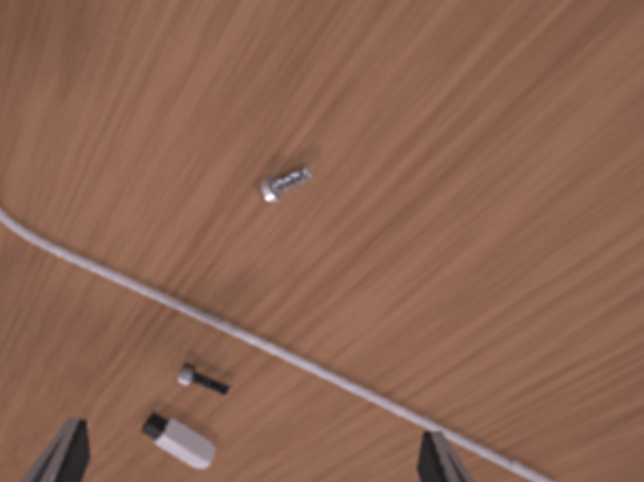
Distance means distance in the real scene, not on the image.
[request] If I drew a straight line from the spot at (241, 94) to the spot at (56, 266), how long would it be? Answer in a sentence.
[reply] Measured in 3D, the distance from the spot at (241, 94) to the spot at (56, 266) is 16.3 centimeters.
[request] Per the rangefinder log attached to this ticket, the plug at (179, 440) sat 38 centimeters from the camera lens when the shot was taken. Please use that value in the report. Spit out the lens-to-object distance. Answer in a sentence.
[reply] In camera coordinates, the plug at (179, 440) has a depth of 38 centimeters.
